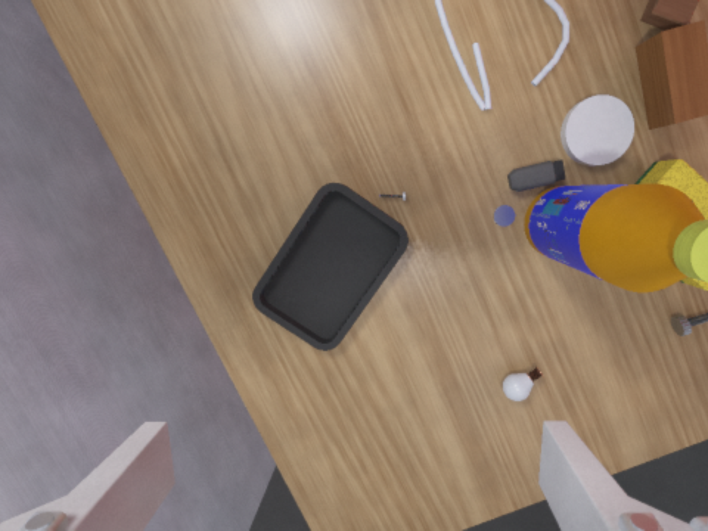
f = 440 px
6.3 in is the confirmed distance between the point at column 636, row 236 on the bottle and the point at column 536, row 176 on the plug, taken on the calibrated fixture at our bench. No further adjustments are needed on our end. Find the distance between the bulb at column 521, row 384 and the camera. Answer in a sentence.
That's 16.3 in.
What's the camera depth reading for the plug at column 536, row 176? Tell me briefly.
Depth: 15.3 in.
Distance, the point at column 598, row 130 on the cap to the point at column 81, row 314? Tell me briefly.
Straight line: 23.8 in.
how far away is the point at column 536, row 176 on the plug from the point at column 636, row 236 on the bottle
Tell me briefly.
6.3 in
